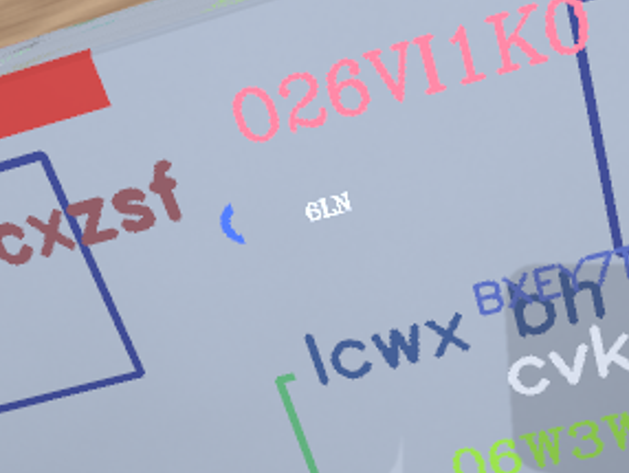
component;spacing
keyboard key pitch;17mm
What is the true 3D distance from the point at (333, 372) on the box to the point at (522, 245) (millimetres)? Approx. 28mm.
